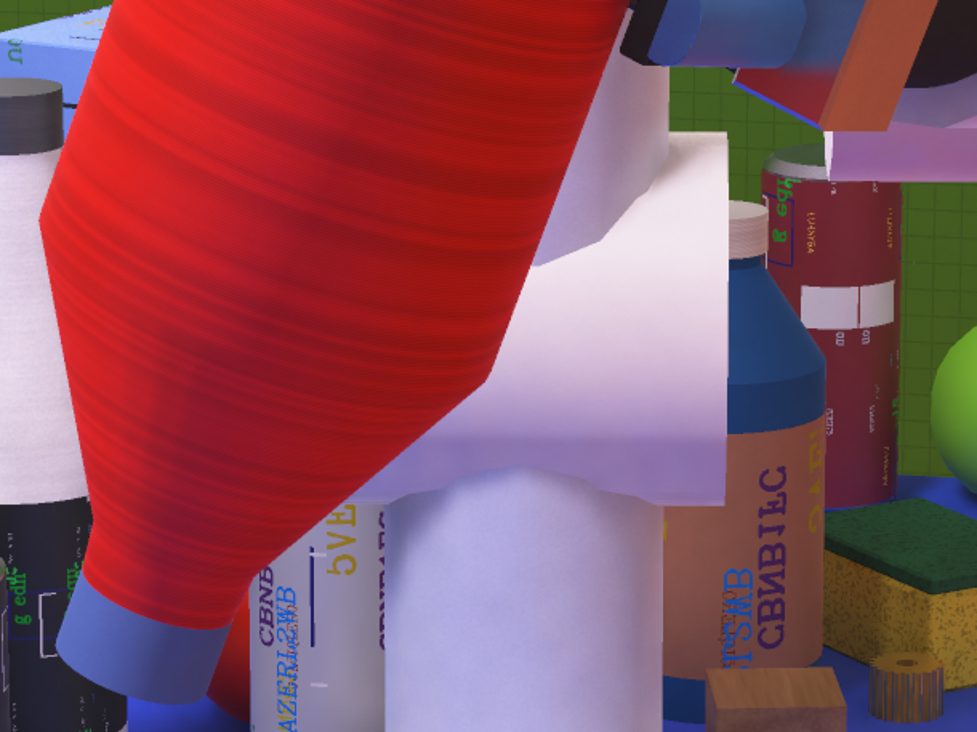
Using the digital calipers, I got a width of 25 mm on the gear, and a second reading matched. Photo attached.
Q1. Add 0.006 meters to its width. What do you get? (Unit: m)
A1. That comes to 0.031 meters.

